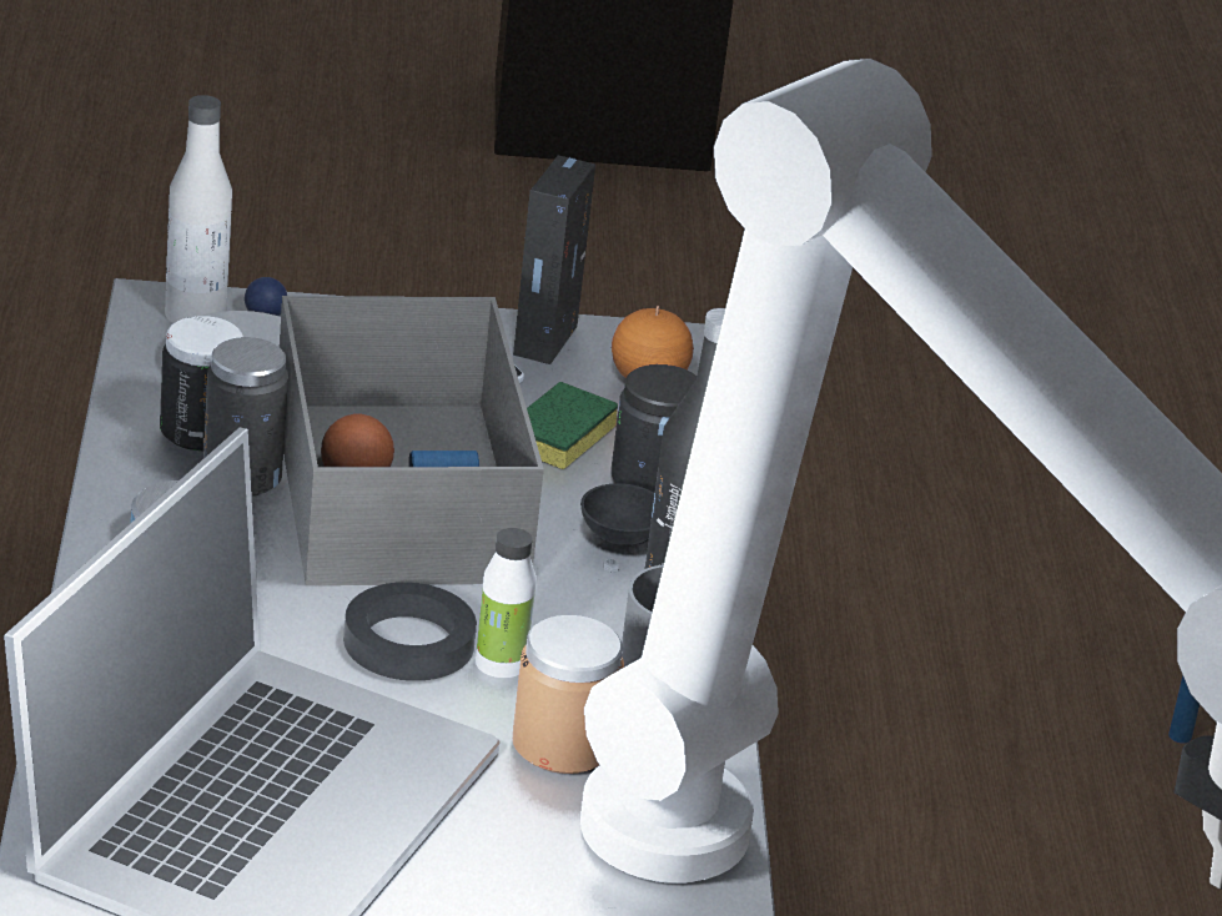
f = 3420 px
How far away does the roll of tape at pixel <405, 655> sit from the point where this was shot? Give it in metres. Looks like 2.87m.
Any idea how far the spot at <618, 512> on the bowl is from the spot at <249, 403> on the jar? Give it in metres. The distance is about 0.35m.
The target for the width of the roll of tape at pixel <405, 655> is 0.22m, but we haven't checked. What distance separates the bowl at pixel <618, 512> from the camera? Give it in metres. Roughly 3.12m.
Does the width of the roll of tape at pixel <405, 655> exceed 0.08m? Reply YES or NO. YES
